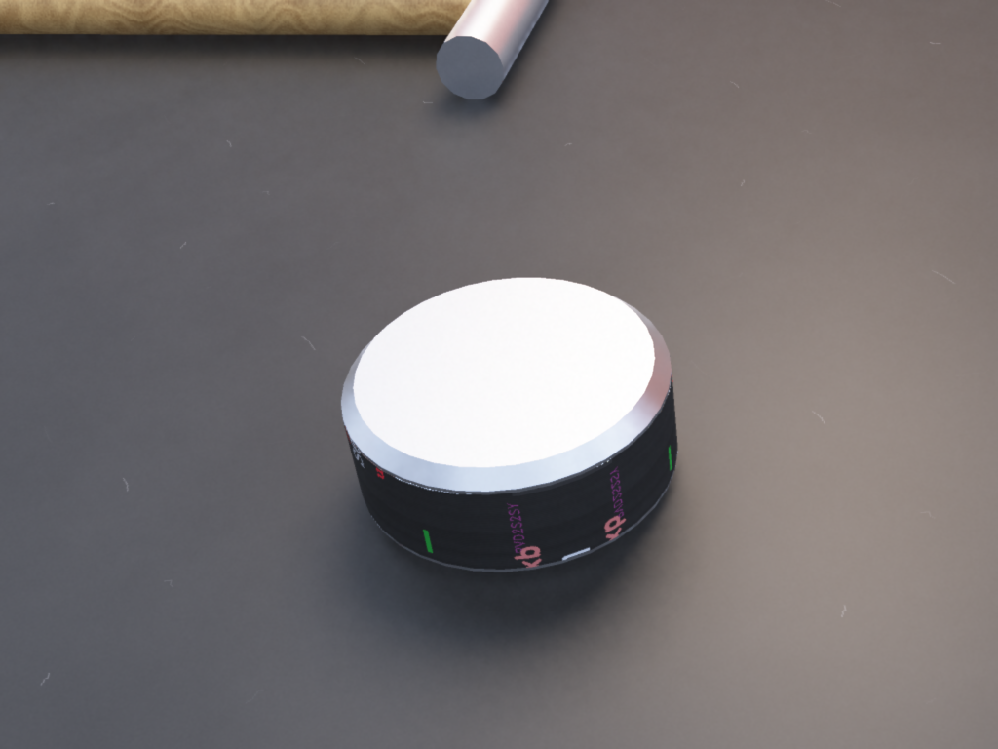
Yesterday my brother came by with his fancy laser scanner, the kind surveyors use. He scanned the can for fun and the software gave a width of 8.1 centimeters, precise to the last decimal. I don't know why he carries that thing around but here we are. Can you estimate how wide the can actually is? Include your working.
Physical size ≈ 8.1 cm (from the question)
So the width is 8.1 cm.
